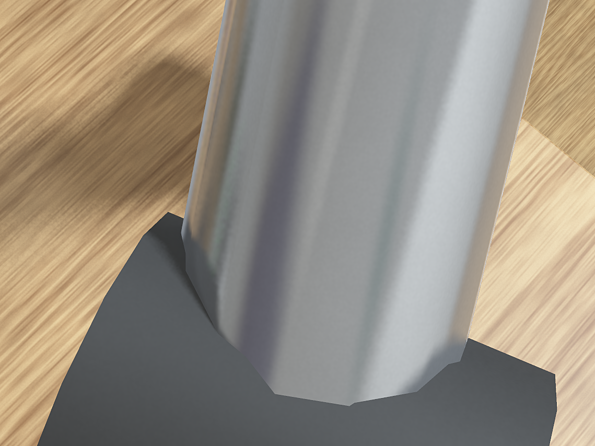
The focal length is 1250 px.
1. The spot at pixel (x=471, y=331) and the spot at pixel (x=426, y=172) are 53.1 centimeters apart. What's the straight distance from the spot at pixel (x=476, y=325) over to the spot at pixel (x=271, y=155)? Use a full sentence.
The distance from the spot at pixel (x=476, y=325) to the spot at pixel (x=271, y=155) is 53.6 centimeters.
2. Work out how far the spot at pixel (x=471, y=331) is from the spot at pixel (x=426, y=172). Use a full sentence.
Going straight from the spot at pixel (x=471, y=331) to the spot at pixel (x=426, y=172) covers 53.1 centimeters.
